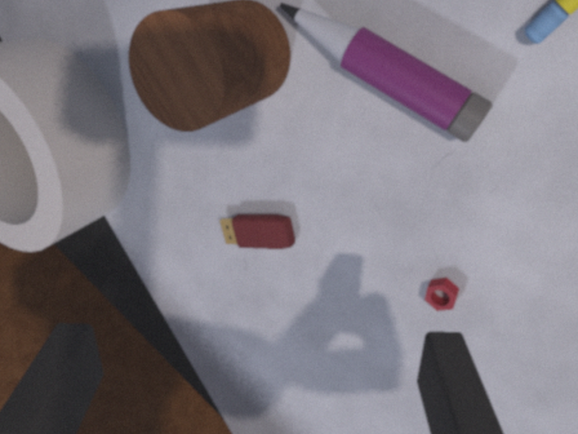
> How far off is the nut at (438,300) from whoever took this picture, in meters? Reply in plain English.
The nut at (438,300) sits 0.225 m from the camera.
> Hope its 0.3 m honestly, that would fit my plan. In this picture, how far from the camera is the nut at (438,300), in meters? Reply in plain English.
Relative to the camera, the nut at (438,300) sits at a depth of 0.225 m.
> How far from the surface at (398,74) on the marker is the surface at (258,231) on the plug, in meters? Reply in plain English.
The Euclidean distance from the surface at (258,231) on the plug to the surface at (398,74) on the marker measures 0.107 m.
